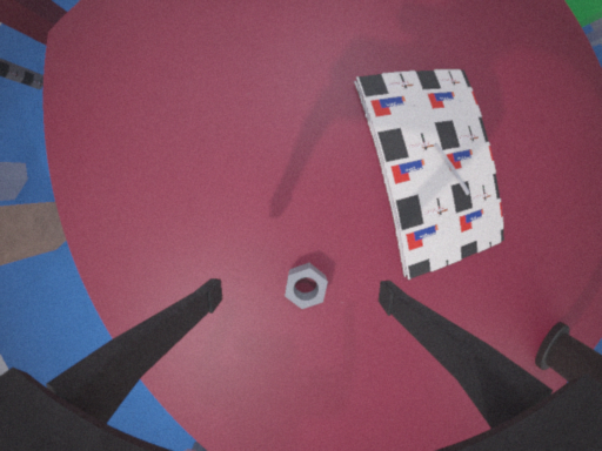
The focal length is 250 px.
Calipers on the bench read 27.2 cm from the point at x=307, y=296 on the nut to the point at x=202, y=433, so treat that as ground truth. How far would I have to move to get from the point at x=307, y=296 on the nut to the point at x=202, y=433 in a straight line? 27.2 cm
